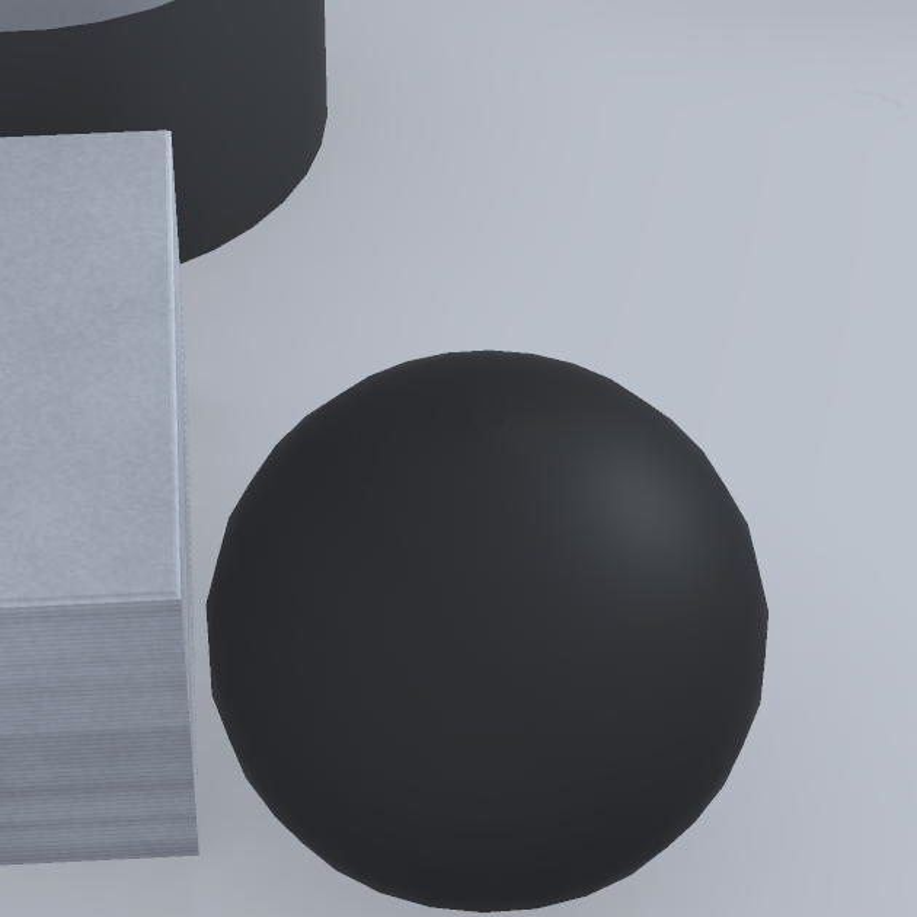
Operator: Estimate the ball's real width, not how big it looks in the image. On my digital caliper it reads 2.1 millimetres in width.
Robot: I think there's been a mix-up: it looks like 55 millimetres, not 2.1 millimetres.
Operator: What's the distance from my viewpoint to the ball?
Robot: 305 millimetres
